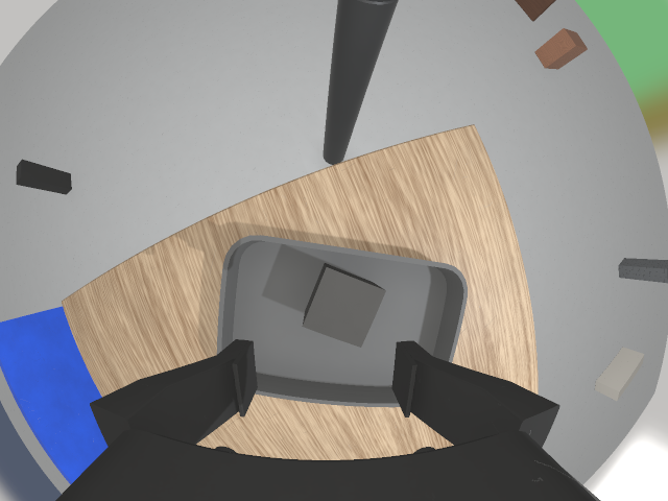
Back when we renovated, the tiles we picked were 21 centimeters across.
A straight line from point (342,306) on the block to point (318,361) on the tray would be 9.3 centimeters long.
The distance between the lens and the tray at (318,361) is 26.1 centimeters.
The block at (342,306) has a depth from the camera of 20.8 centimeters.
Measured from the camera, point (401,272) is 26.5 centimeters away.
